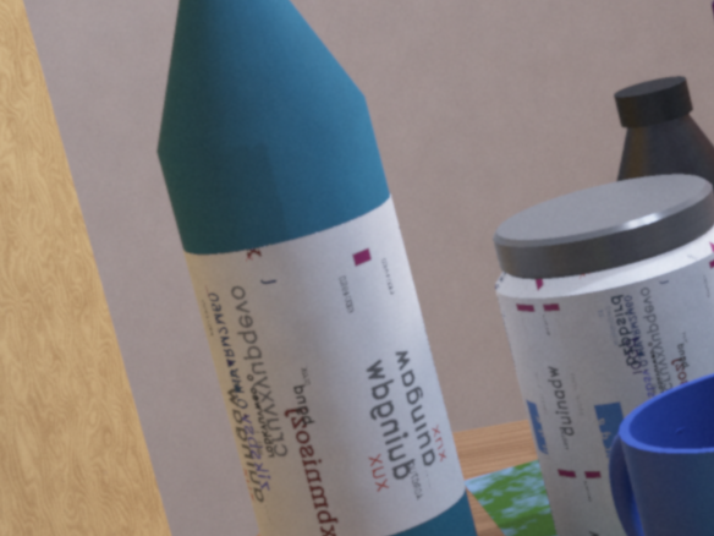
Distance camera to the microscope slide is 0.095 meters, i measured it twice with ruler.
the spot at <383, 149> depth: 4.289 meters
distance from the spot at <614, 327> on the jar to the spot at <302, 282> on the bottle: 0.113 meters
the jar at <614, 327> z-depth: 0.97 meters
